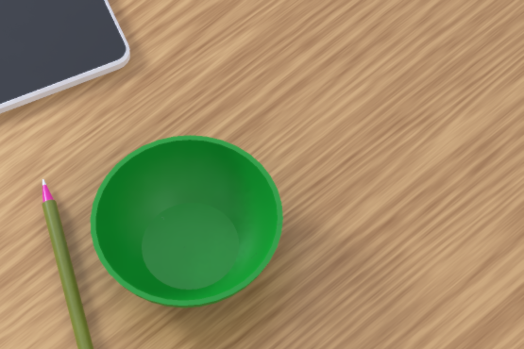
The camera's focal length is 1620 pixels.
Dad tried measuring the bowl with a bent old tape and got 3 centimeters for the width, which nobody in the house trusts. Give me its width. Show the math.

Depth ≈ 88.0 cm
Edges: (121, 285), (251, 155)
Apparent span = sqrt((251 - 121)^2 + (285 - 155)^2) = 184 px
True span = depth * apparent span / focal length = 88.0 * 184 / 1620 = 10.0 cm
